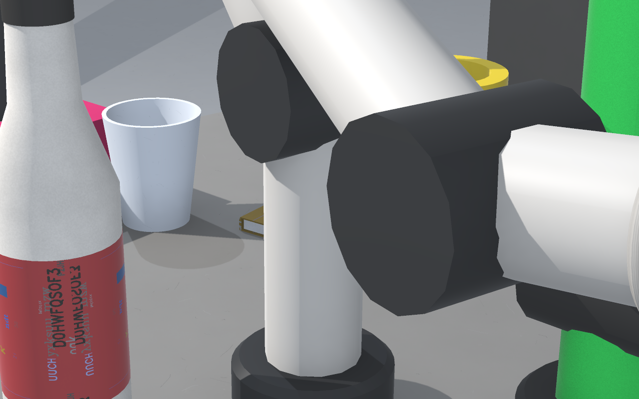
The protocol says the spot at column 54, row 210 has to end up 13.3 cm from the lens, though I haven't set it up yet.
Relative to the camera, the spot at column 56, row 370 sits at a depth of 54.4 cm.
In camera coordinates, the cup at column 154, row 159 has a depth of 81.7 cm.
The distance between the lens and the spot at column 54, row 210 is 51.6 cm.
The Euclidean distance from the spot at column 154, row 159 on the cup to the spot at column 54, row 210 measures 30.2 cm.
